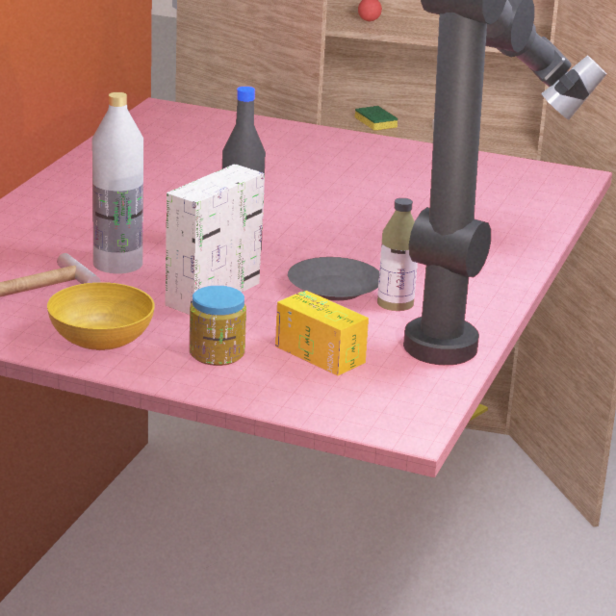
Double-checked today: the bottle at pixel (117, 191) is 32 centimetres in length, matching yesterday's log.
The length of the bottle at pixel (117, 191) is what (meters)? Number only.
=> 0.32
